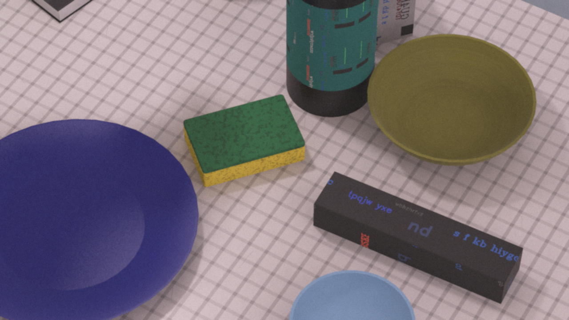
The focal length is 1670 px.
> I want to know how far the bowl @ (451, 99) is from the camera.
1.67 meters
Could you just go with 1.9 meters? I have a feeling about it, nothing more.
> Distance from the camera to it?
1.67 meters
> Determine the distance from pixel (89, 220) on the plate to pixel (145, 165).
0.08 meters
